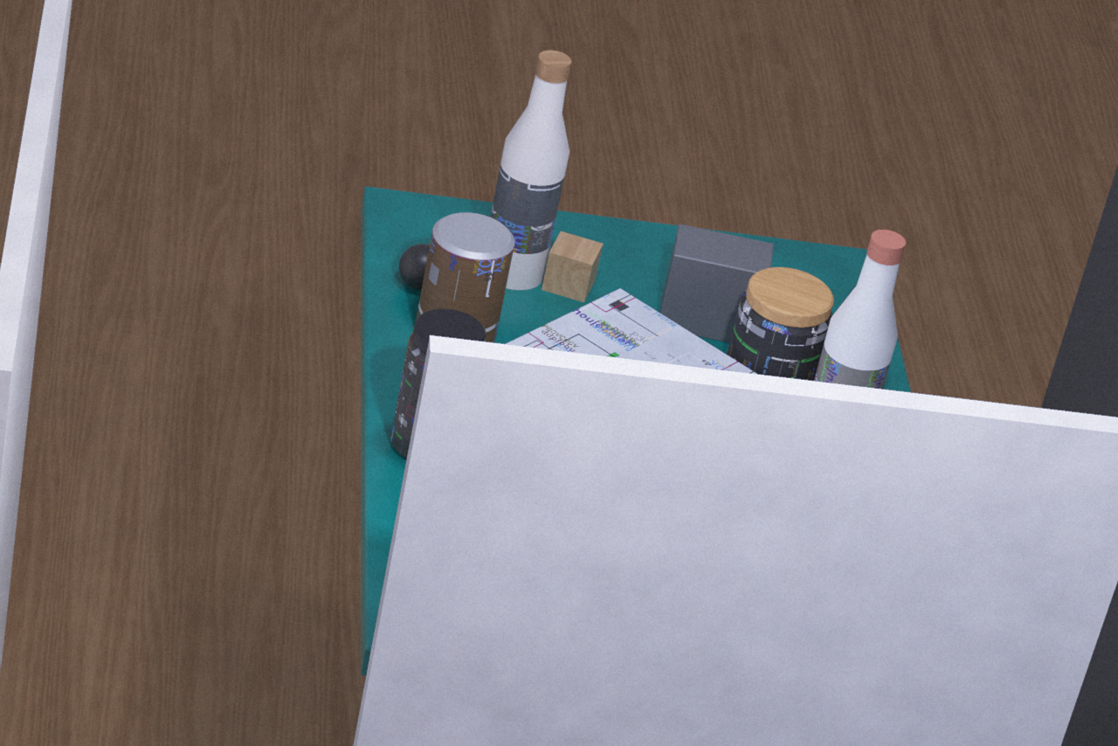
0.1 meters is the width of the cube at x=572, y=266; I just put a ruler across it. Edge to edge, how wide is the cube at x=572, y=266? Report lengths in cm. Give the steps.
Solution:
Real size = 10.0 cm (as stated)
There's nothing to calculate: the width is 10.0 cm.
